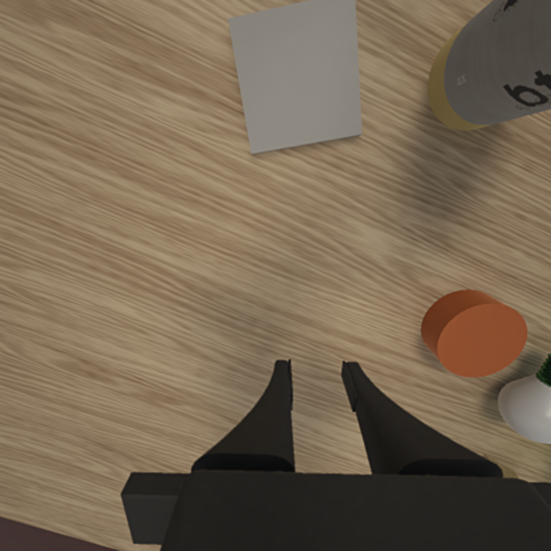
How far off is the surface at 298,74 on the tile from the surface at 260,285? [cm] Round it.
about 11cm
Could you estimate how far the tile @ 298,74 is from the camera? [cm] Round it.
about 13cm
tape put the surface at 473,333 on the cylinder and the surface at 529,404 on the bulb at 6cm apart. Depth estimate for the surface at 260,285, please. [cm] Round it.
about 17cm
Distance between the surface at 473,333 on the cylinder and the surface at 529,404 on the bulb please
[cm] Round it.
6cm
